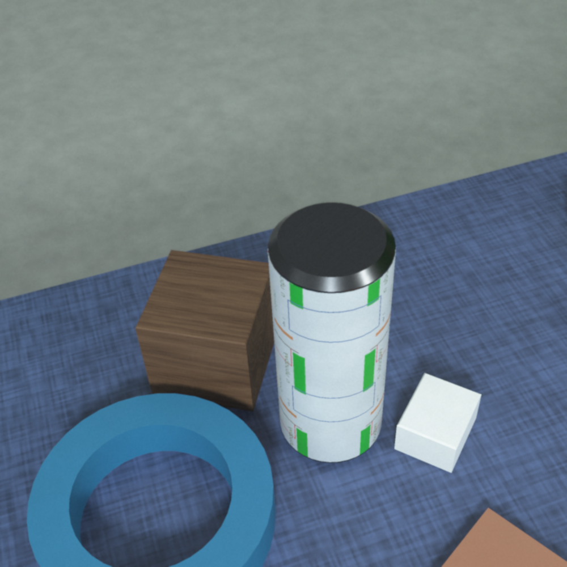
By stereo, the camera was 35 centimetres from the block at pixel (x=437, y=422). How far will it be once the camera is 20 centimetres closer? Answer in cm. That comes to 15 centimetres.
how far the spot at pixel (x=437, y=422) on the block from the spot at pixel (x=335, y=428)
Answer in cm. Straight line: 4.5 centimetres.
